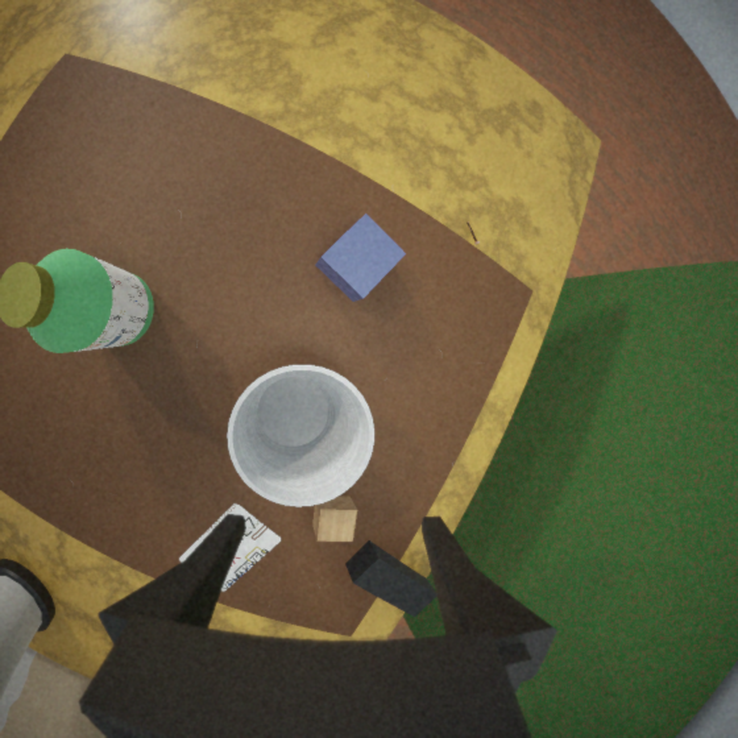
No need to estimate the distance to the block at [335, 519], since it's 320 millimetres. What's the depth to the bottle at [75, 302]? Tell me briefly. That's 164 millimetres.
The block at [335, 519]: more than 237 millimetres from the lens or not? yes
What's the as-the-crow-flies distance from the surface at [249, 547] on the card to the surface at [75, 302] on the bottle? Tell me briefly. It comes to 282 millimetres.
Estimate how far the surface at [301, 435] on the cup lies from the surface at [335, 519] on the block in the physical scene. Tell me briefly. Straight line: 84 millimetres.
